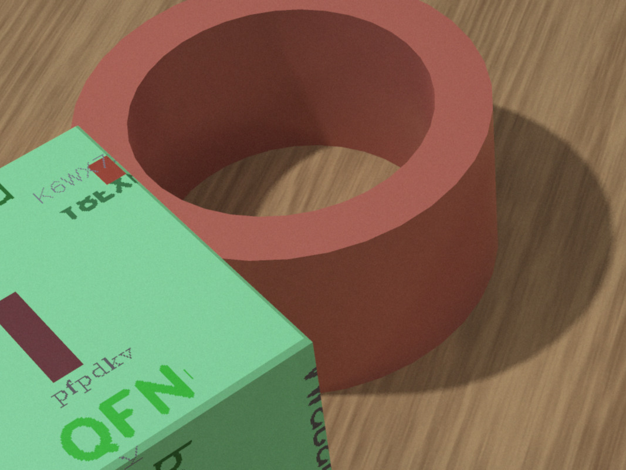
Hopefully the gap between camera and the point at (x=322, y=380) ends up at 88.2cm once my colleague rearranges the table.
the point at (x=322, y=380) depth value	44cm
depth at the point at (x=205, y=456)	25cm
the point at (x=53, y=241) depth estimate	26.9cm
